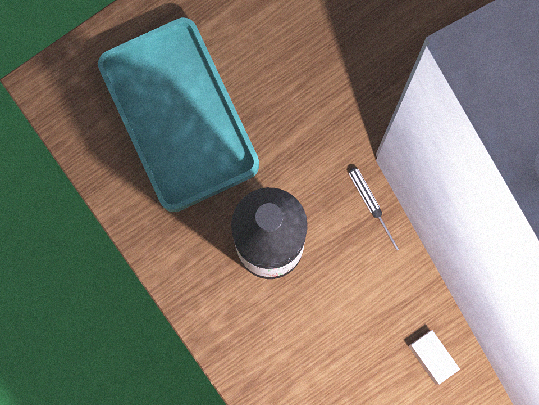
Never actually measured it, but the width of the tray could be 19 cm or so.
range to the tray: 184 cm
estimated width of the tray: 14 cm
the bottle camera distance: 152 cm
